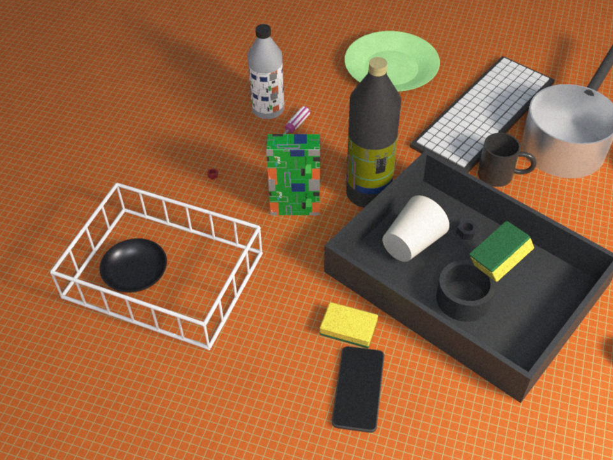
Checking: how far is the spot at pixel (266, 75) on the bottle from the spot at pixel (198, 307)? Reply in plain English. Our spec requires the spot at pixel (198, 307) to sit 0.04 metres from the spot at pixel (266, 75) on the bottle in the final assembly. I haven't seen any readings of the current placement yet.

roughly 0.5 metres

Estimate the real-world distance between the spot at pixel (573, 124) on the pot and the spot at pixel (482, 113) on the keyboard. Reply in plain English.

approx 0.19 metres

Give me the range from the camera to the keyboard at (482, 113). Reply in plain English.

Around 1.67 metres.

